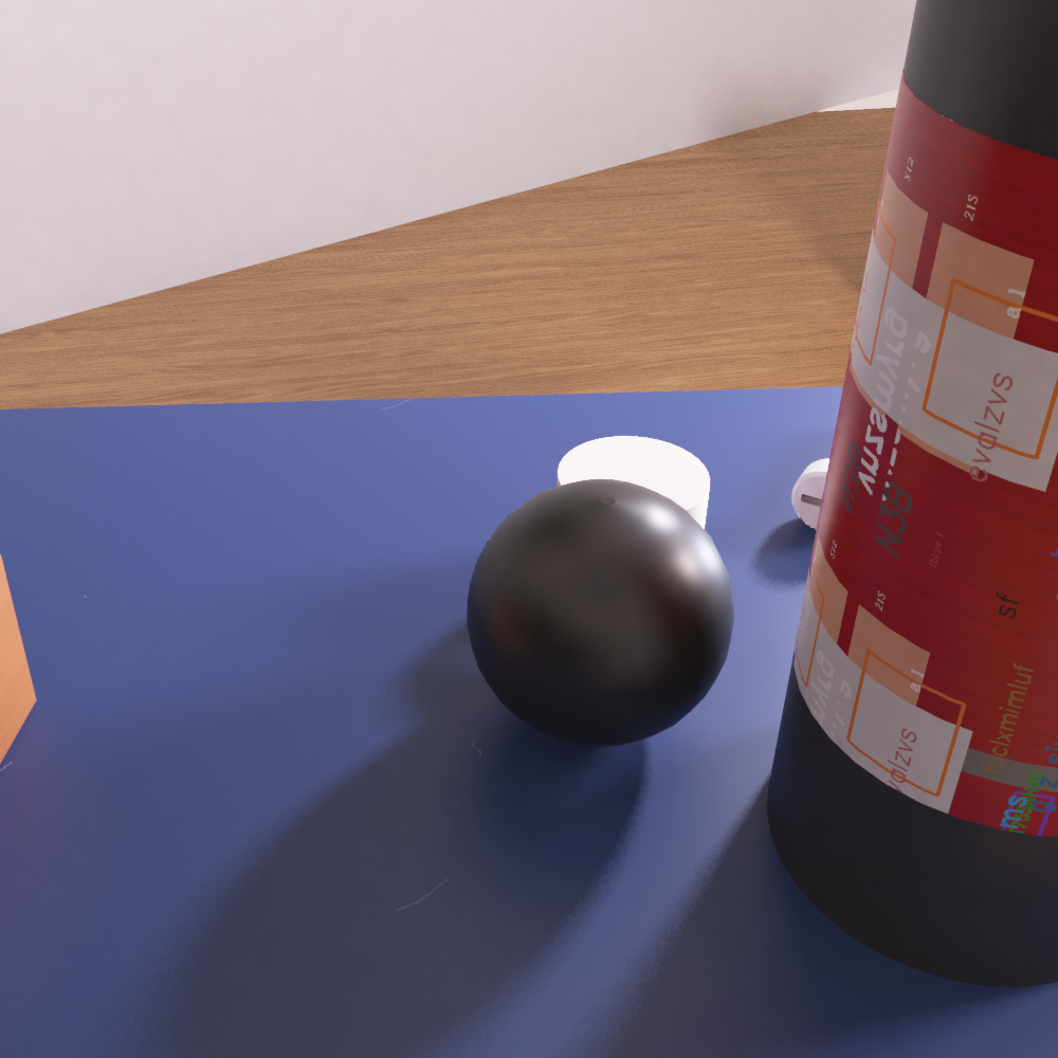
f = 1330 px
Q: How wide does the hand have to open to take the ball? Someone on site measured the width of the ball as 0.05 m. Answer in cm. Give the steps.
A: Real size = 5.0 cm (as stated)
No estimate is needed, so the answer is 5.0 cm.
